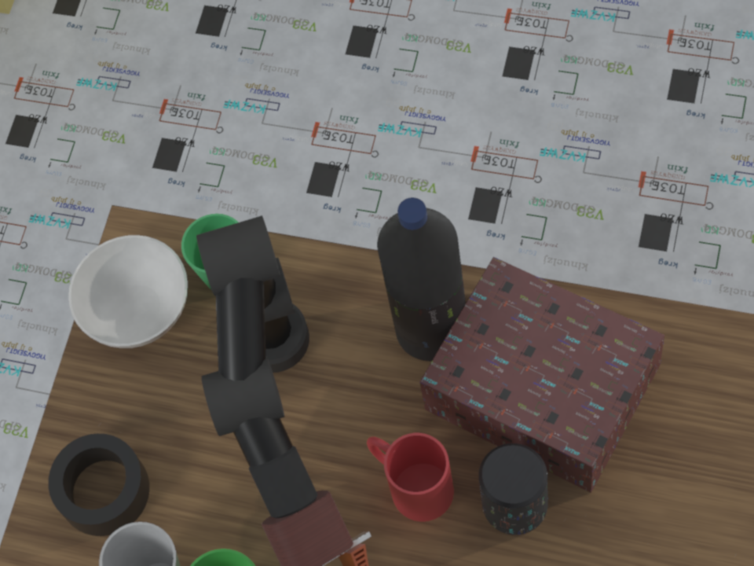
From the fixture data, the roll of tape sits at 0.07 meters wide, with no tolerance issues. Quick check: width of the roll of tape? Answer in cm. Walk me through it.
Physical size ≈ 7.0 cm (from the question)
So the width is 7.0 cm.
